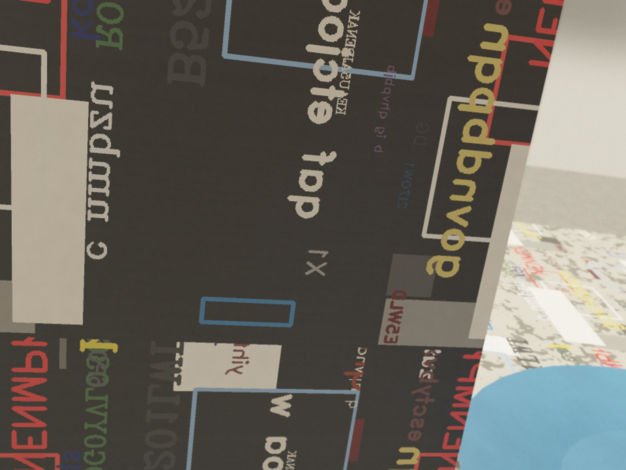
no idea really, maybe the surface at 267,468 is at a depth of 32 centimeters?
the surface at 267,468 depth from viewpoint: 27.9 centimeters
